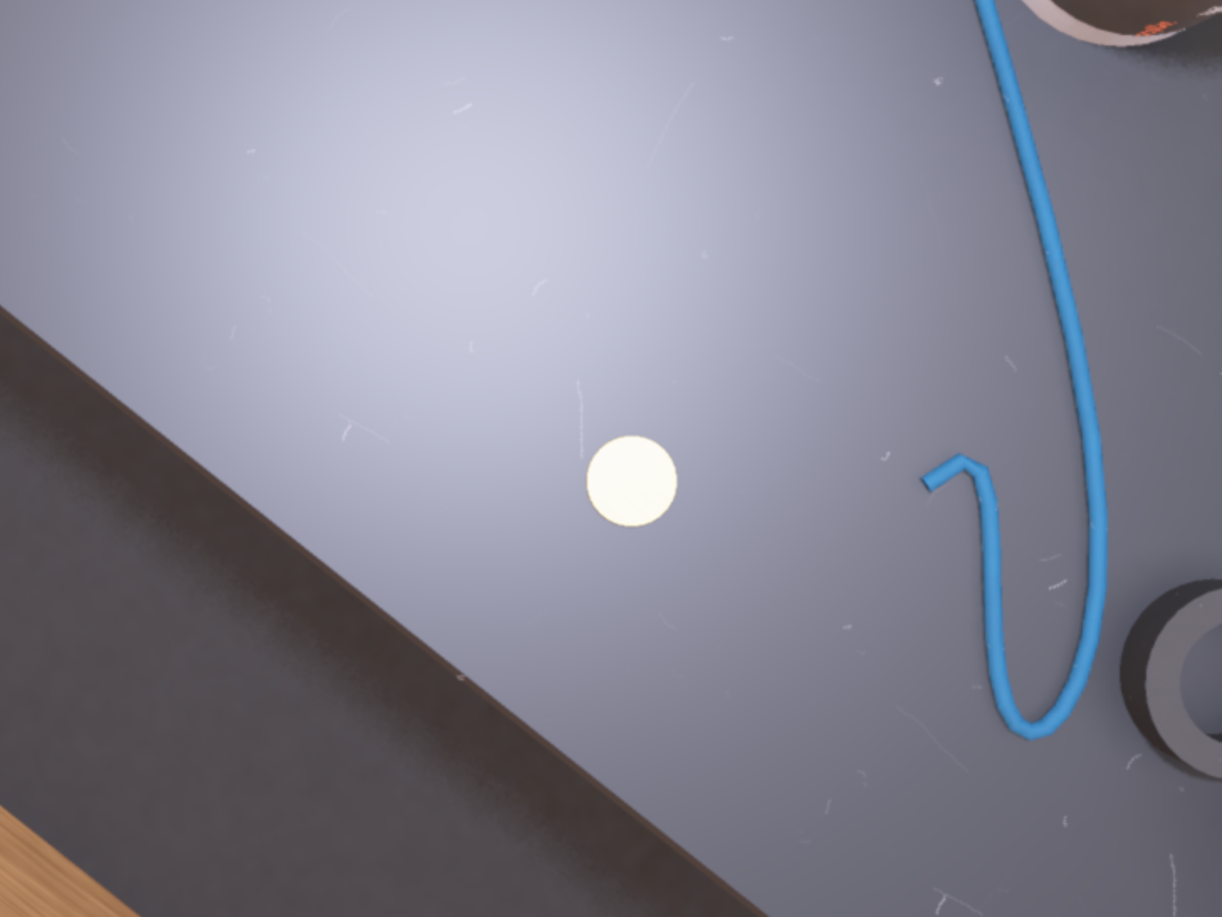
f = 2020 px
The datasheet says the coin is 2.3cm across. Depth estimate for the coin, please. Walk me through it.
Physical size = 2.3 cm (from the question)
Edges: (586, 481), (675, 481)
Size in the image = 675 - 586 = 89 px
Distance = focal length * physical size / size in the image = 2020 * 2.3 / 89 = 52.2 cm
